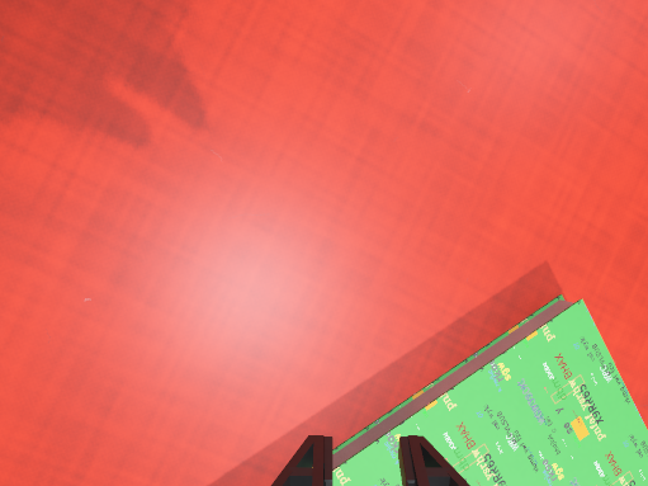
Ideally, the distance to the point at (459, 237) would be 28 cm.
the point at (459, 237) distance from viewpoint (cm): 24.5
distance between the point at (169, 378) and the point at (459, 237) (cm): 13.3
